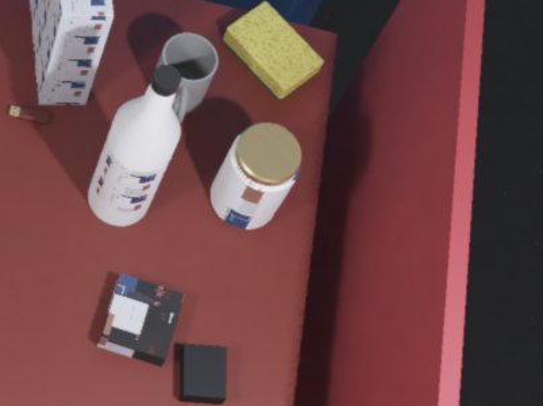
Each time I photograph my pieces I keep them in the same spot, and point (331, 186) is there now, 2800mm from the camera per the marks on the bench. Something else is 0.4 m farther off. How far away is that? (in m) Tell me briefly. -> It works out to 3.2 m.
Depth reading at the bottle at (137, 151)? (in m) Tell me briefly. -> It's 2.2 m away.
